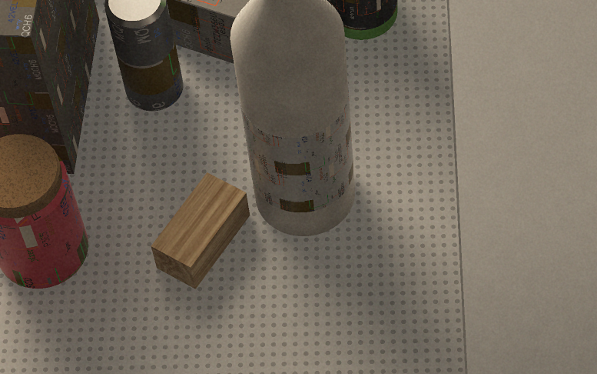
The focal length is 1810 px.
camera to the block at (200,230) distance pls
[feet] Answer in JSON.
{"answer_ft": 5}
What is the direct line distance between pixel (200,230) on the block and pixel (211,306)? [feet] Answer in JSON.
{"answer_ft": 0.2}
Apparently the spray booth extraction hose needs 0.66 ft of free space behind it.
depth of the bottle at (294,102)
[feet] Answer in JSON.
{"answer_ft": 4.6}
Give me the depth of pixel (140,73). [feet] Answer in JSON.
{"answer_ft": 5.2}
